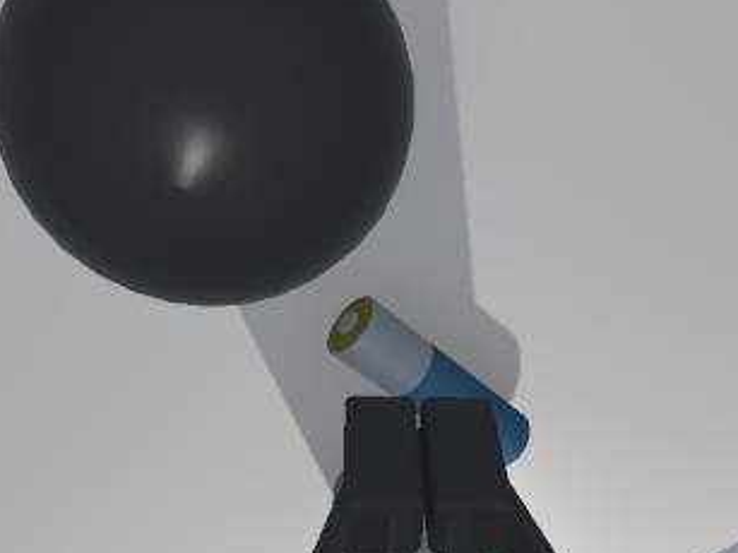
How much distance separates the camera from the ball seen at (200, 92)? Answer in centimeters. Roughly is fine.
about 8 cm
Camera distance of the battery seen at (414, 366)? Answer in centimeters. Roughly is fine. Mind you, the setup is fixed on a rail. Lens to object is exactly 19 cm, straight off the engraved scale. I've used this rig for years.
19 cm
